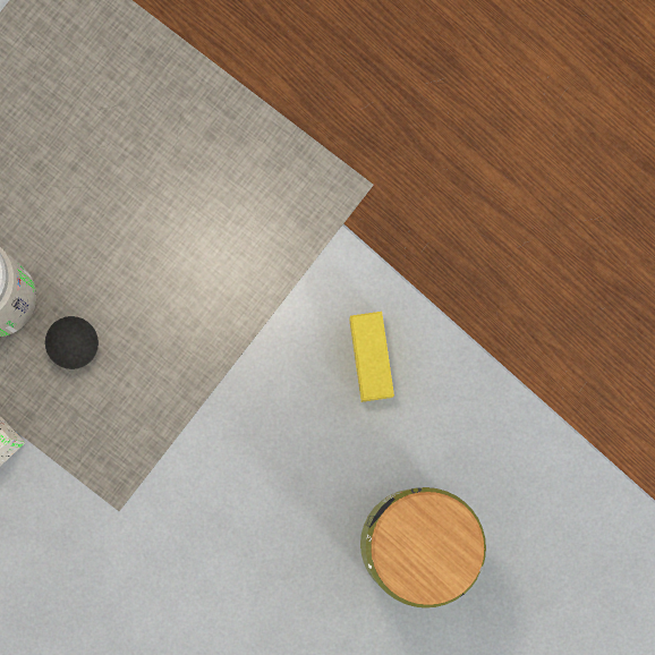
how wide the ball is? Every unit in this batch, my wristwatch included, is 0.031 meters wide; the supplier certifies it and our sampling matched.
0.04 meters

